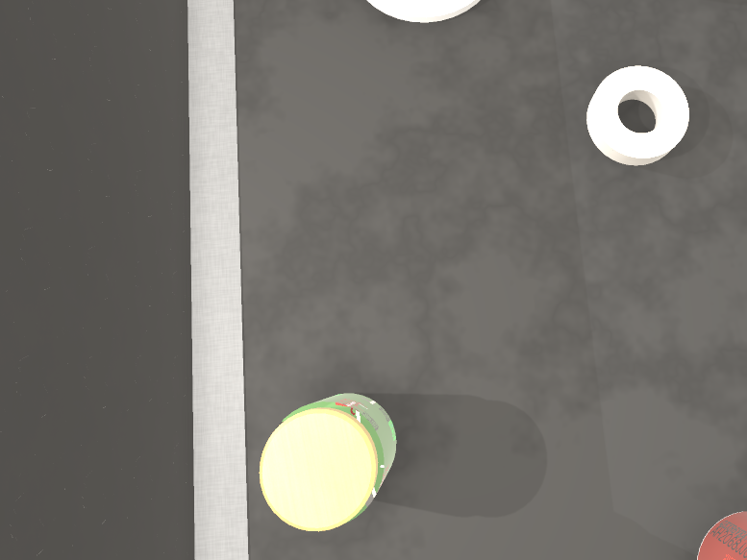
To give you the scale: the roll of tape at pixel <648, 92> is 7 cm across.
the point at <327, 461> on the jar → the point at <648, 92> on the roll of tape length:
32 cm
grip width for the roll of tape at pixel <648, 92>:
7 cm
